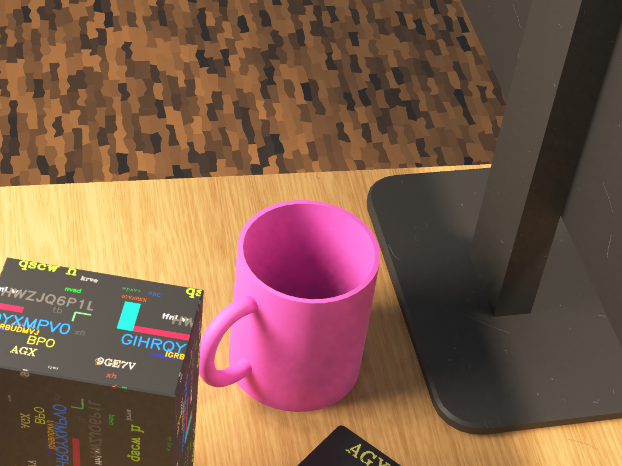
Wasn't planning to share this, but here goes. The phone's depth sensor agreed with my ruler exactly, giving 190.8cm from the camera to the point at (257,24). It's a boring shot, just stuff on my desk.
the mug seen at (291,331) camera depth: 58.6cm
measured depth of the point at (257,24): 190.8cm
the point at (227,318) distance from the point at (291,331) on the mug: 2.8cm
